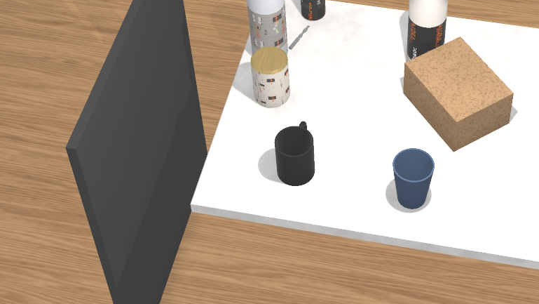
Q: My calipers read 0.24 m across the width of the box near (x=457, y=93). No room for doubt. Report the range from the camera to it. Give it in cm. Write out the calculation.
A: Actual size = 24.0 cm (from the question)
Edges: (424, 53), (491, 132)
Apparent size = √((491 − 424)² + (132 − 53)²) = 104 px
Focal length ≈ 1130 px
Distance = focal length × actual size ÷ apparent size = 1130 × 24.0 ÷ 104 = 260.8 cm
